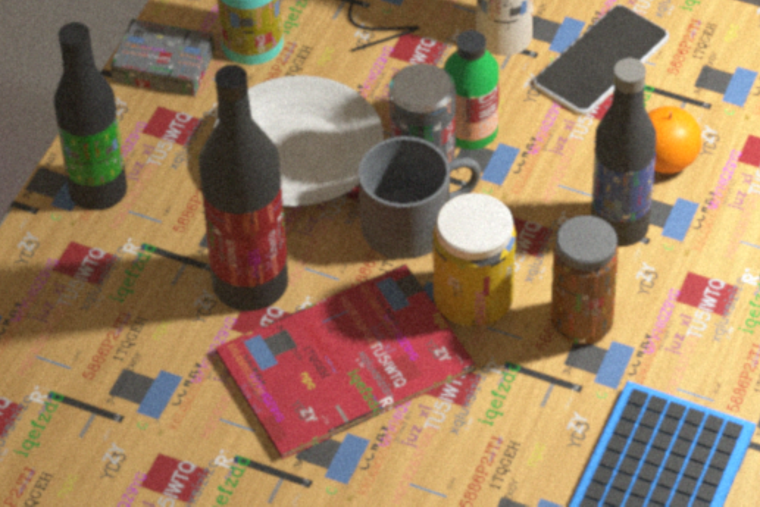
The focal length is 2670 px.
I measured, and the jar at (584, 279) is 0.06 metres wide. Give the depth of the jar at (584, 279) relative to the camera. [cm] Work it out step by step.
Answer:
Physical size ≈ 6.0 cm, as given
Opposite edges: (551, 278), (614, 281)
Apparent size = √((614 − 551)² + (281 − 278)²) = 63 px
Distance from the camera = focal length × physical size ÷ apparent size = 2670 × 6.0 ÷ 63 = 254.3 cm
